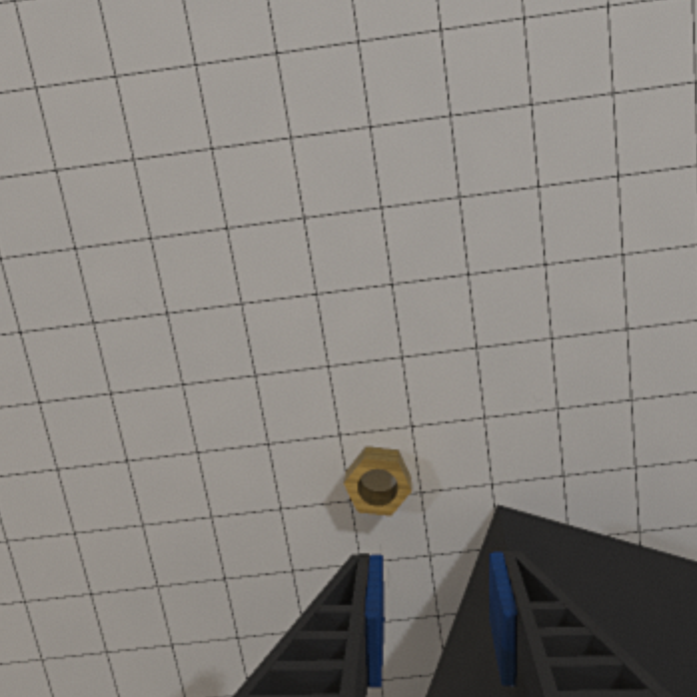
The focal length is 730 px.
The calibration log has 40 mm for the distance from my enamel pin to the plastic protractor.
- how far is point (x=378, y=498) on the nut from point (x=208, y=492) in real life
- Roughly 39 mm.
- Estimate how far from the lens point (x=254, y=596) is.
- Roughly 175 mm.
